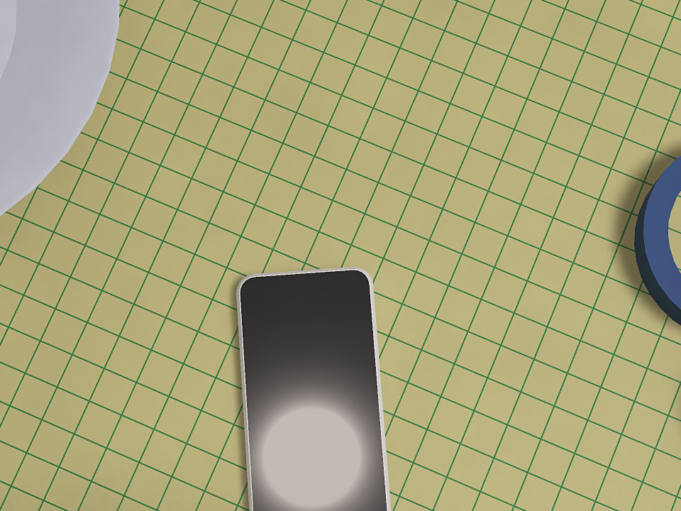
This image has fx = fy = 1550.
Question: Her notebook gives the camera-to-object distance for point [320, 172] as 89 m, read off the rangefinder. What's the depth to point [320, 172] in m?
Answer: 89 m can't be right. It looks like about 0.792 m.

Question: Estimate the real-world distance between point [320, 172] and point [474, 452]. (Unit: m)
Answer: around 0.161 m

